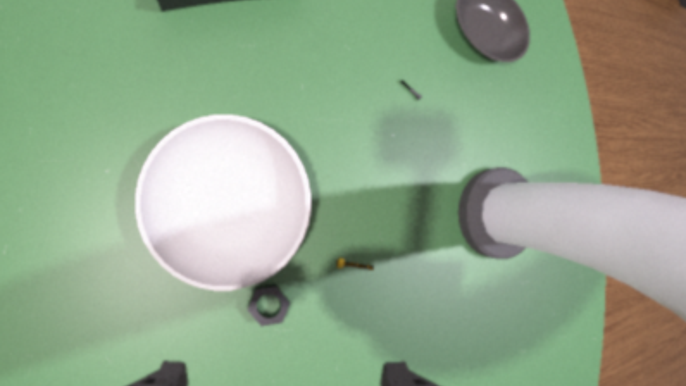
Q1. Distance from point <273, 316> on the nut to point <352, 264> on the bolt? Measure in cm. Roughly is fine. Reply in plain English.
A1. Measured point to point, point <352, 264> on the bolt and point <273, 316> on the nut are 8 centimetres apart.

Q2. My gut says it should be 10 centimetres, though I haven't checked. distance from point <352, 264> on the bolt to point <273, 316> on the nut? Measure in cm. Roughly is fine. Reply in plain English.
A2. As the crow flies, point <352, 264> on the bolt to point <273, 316> on the nut is 8 centimetres.

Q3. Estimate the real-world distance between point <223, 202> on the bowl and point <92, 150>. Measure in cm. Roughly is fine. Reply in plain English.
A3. The segment joining point <223, 202> on the bowl and point <92, 150> has a length of 13 centimetres.

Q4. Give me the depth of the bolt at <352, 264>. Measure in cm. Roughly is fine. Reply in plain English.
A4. The scene depth at the bolt at <352, 264> is 35 centimetres.

